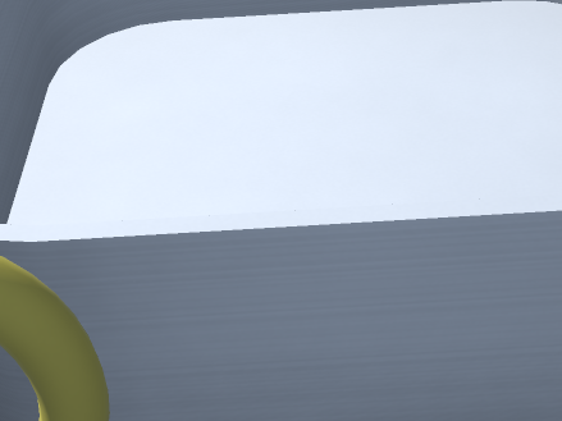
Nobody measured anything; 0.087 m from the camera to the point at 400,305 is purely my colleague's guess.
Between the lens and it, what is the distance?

roughly 0.19 m

